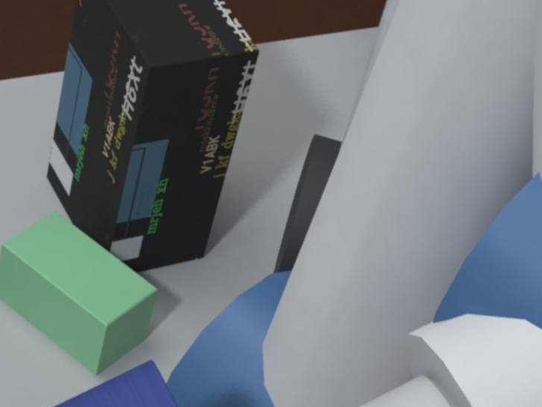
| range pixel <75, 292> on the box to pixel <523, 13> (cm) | 40.2 |
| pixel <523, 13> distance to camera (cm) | 52 |
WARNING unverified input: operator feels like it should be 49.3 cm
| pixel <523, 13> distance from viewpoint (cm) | 52 |
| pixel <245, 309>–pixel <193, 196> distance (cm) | 24.3 |
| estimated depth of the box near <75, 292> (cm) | 85.9 |
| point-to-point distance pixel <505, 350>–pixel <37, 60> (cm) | 173.6 |
